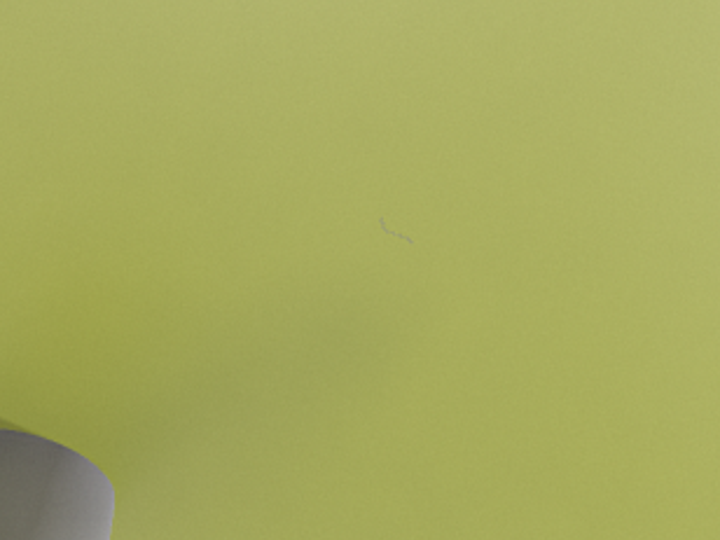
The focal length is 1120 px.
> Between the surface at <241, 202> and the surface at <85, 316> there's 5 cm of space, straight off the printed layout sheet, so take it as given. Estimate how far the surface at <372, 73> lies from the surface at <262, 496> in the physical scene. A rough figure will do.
about 13 cm
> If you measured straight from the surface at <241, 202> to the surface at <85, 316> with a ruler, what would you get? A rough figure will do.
5 cm
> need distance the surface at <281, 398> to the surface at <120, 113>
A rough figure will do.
about 8 cm
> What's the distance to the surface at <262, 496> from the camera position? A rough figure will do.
about 28 cm
